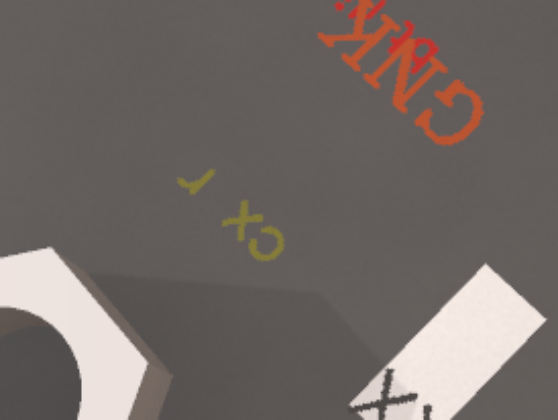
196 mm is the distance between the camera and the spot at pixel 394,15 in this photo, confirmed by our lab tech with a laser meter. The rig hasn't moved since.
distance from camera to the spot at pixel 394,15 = 196 mm.
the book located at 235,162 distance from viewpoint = 193 mm.
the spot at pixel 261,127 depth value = 194 mm.
